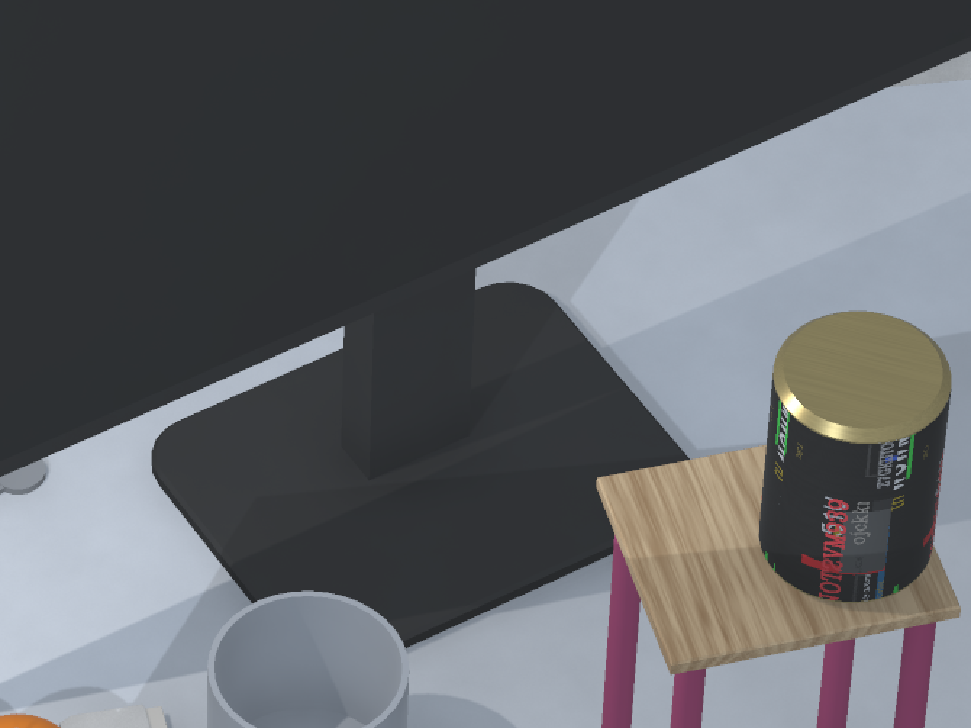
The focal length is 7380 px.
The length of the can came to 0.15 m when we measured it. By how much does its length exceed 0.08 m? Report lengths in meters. 0.07 m
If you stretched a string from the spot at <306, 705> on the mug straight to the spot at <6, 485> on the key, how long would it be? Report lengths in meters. Approx. 0.23 m
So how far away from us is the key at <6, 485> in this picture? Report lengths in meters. Approx. 4.12 m
